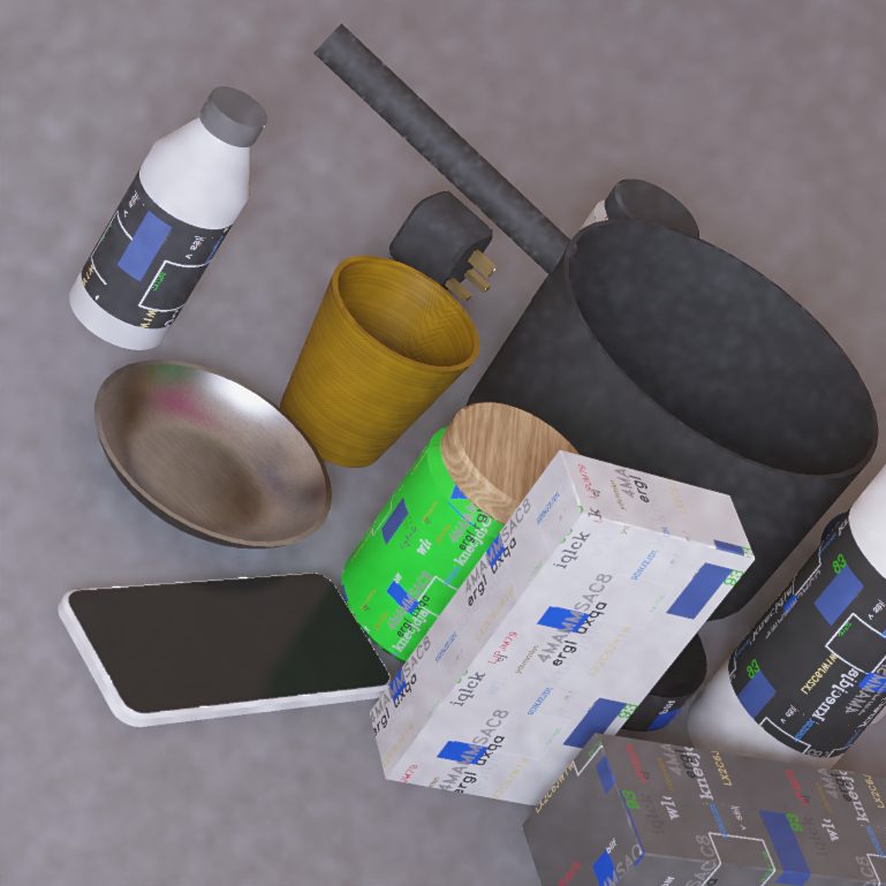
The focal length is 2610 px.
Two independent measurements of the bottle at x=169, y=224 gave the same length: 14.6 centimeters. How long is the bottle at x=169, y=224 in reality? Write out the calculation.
Physical span = 14.6 cm (your figure)
So the length is 14.6 cm.
